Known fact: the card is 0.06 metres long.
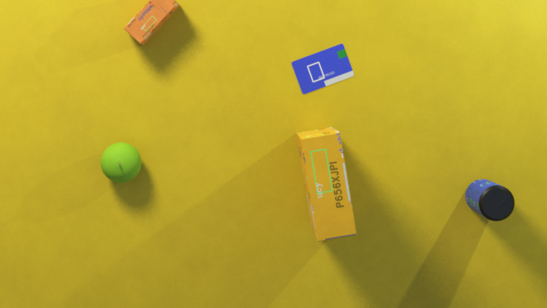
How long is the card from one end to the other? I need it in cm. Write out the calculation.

Physical size = 6.0 cm (given)
So the length is 6.0 cm.
